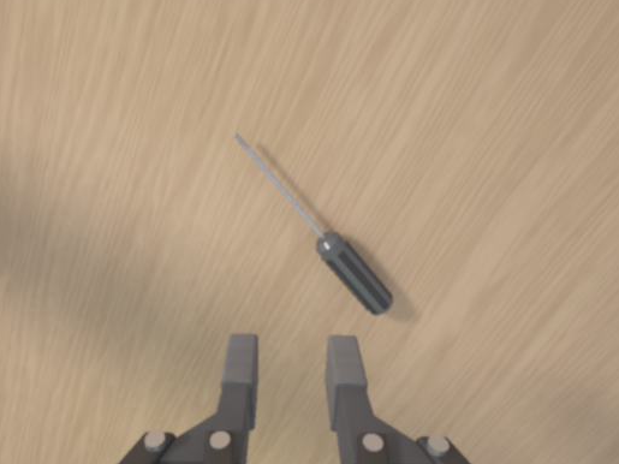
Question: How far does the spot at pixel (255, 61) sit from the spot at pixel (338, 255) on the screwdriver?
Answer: 11.4 cm

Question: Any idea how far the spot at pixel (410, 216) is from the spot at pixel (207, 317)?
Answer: 14.7 cm

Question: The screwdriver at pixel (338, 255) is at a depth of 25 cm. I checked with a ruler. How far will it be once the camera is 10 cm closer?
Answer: 15 cm

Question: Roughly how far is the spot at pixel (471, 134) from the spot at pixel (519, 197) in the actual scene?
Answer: 5.1 cm

